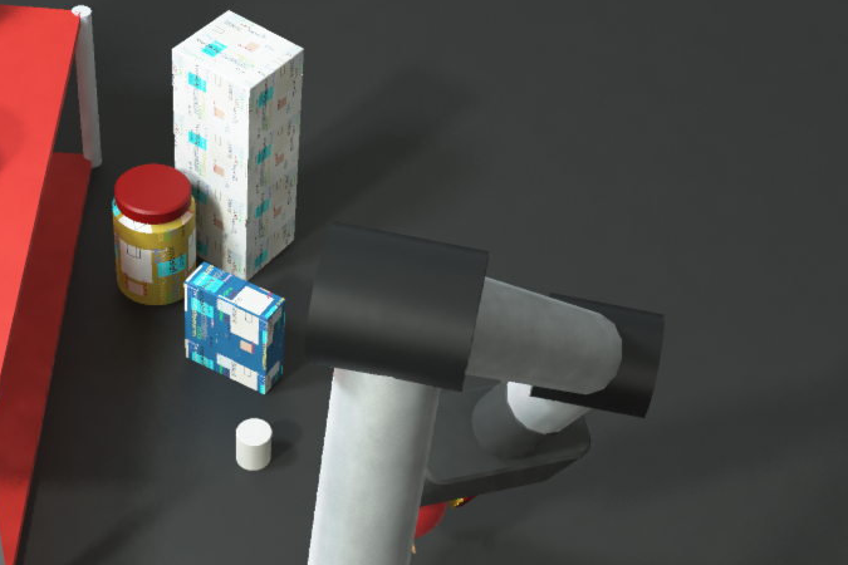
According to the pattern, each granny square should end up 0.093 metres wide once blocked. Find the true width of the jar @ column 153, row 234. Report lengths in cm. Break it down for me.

Depth ≈ 122.7 cm
Edge pixels: (114, 234), (195, 234)
Apparent size = 195 - 114 = 81 px
Focal length ≈ 1510 px
True size = depth * apparent size / focal length = 122.7 * 81 / 1510 = 6.6 cm
